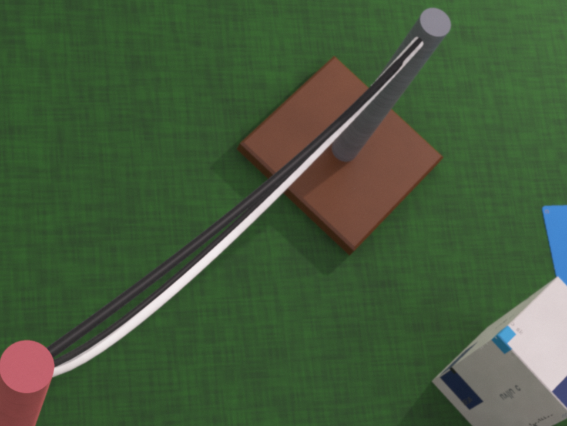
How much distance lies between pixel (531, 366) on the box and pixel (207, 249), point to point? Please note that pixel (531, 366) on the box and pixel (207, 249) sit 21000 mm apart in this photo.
21000 mm can't be right. It looks like about 243 mm.
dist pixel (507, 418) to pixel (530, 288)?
approximately 141 mm
